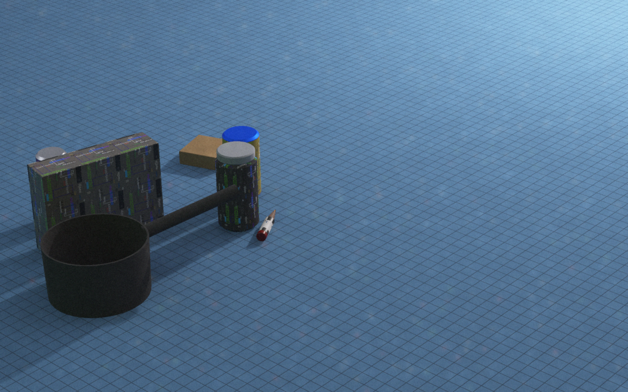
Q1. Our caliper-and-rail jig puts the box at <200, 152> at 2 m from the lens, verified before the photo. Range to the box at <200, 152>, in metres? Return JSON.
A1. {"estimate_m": 2}

